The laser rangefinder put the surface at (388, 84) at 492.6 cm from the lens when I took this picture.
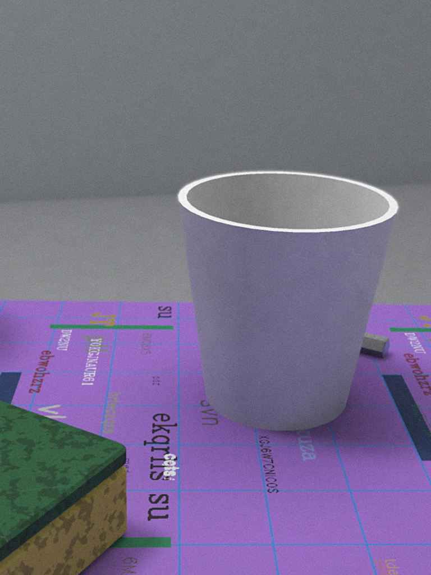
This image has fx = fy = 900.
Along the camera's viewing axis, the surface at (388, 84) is 492.6 cm out.
